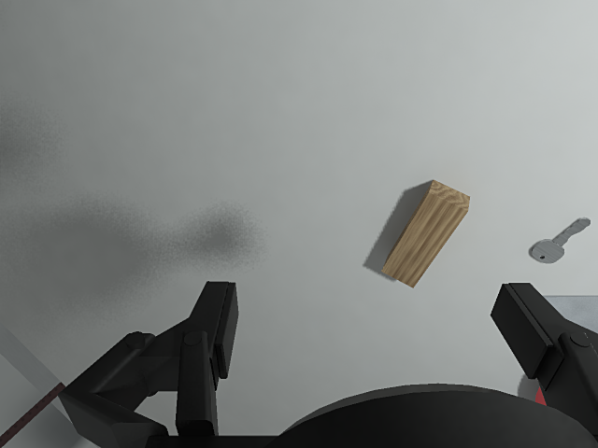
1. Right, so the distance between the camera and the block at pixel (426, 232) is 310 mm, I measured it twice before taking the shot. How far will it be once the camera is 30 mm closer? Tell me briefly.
Going by the figure you gave, it's 280 mm.
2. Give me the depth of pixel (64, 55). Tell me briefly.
It's 416 mm away.
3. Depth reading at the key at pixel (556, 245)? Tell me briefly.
Depth: 294 mm.
